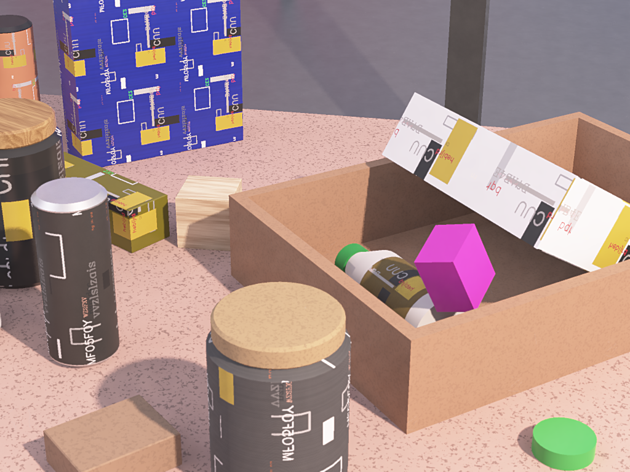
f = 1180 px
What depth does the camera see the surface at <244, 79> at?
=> 3.561 m
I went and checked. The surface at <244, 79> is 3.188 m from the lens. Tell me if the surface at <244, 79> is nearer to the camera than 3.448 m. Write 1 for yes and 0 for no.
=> 1
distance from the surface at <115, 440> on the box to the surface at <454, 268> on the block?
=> 0.228 m
